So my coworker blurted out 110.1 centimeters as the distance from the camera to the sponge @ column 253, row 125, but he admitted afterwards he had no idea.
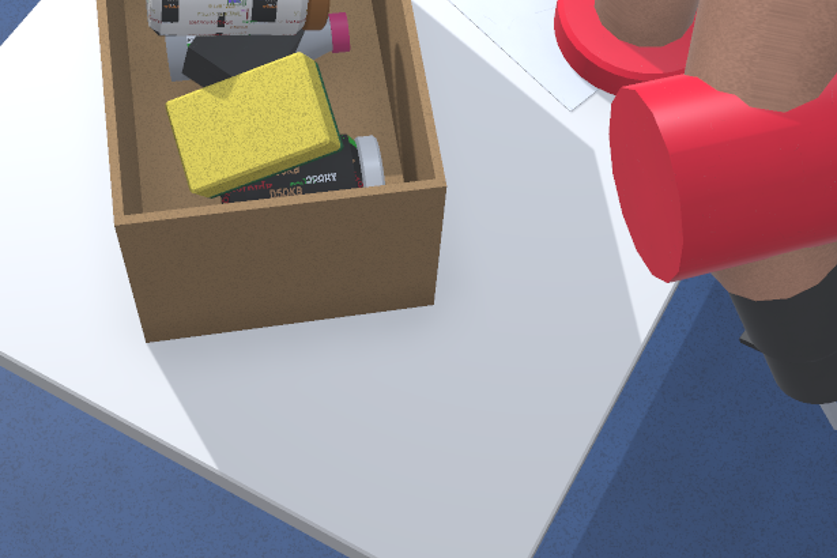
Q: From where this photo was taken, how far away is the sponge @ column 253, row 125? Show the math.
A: Real size ≈ 6.9 cm
Opposite edges: (235, 76), (271, 176)
Size in the image = sqrt((271 - 235)^2 + (176 - 76)^2) = 106 px
Focal length ≈ 1580 px
Depth = focal length * real size / size in the image = 1580 * 6.9 / 106 = 102.8 cm
